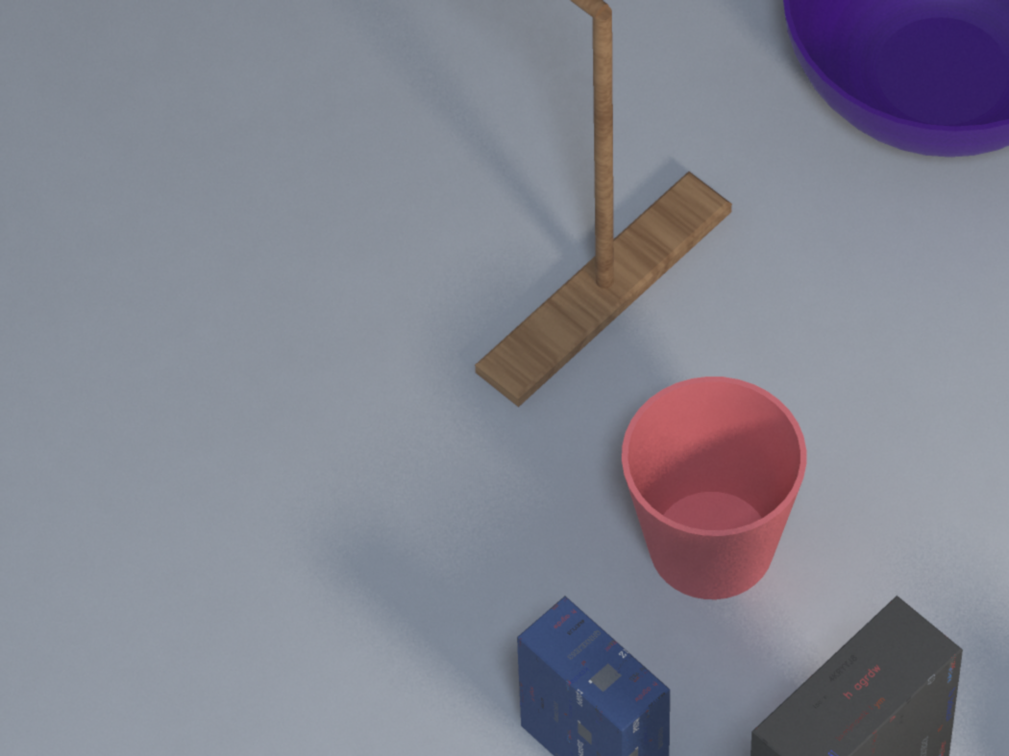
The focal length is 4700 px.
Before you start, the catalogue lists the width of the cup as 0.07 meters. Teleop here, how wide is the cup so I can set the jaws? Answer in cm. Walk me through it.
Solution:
Real span = 7.0 cm, as given
Answer: 7.0 cm
